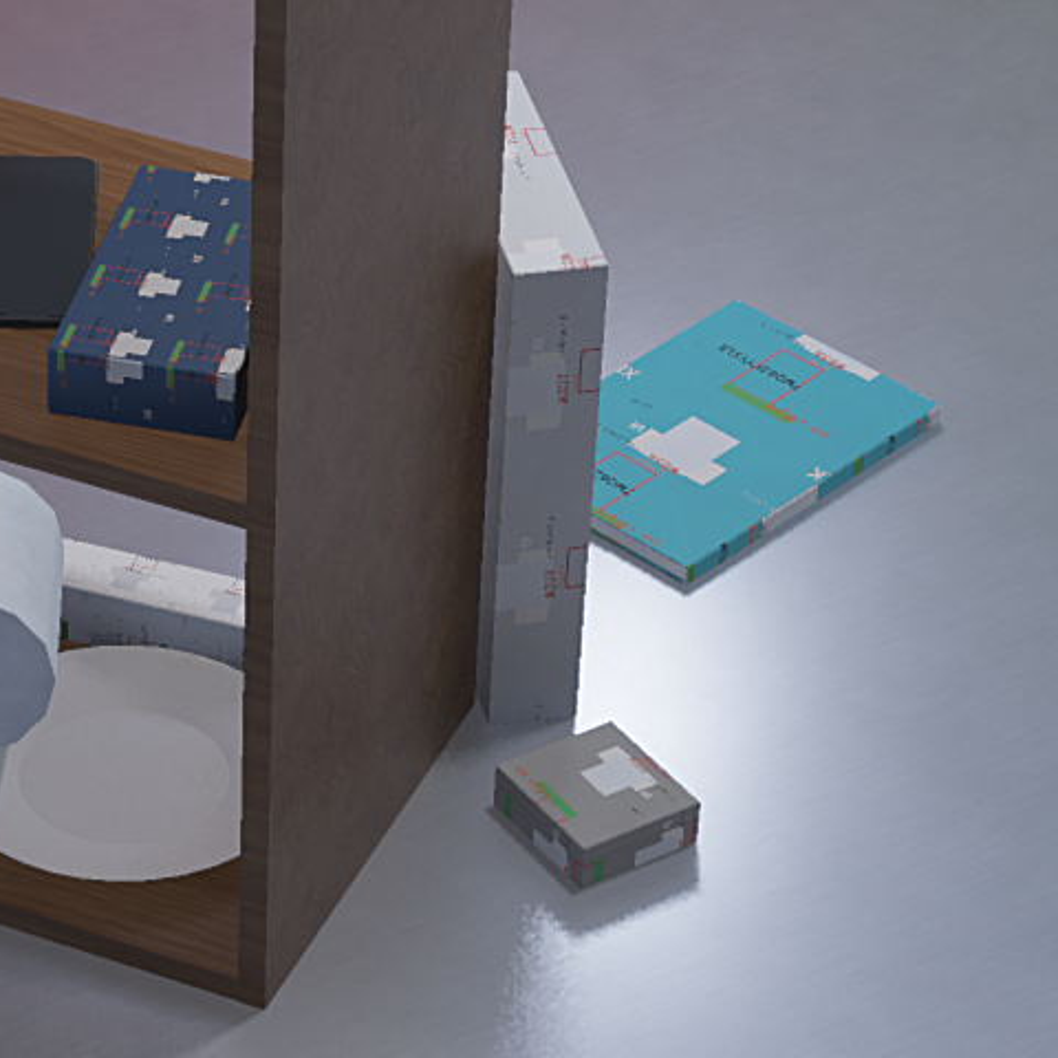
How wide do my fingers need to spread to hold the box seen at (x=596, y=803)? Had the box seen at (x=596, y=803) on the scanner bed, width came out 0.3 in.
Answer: 0.3 in can't be right. It looks like about 0.3 ft.
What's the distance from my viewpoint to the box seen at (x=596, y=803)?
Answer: 8.4 ft
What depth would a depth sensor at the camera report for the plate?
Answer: 8.5 ft
